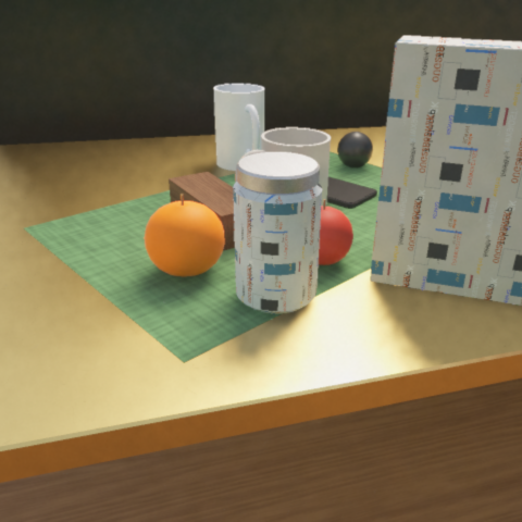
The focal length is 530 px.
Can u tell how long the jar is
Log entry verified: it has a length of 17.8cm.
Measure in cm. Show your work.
Actual size ≈ 17.8 cm (your figure)
Answer: 17.8 cm
